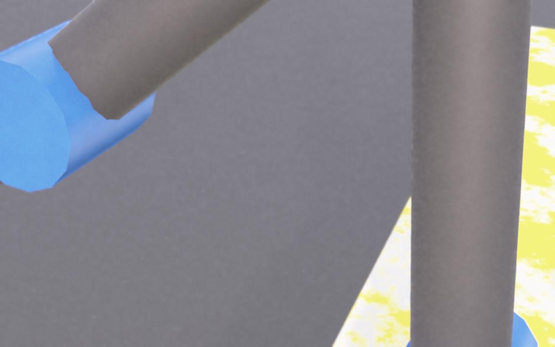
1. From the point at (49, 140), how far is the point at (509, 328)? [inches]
10.3
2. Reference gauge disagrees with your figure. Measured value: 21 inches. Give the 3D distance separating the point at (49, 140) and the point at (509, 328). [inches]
21
